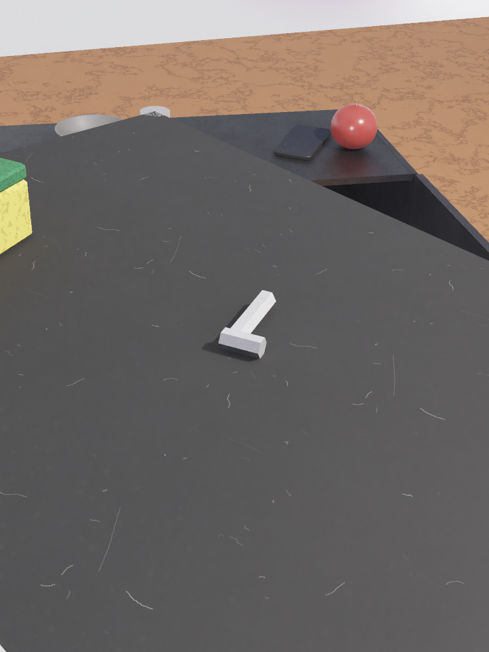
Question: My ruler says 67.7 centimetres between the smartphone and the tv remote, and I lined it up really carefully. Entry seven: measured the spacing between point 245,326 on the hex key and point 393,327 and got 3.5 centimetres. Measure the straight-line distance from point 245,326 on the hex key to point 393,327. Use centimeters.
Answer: That's given as 3.5 centimetres.

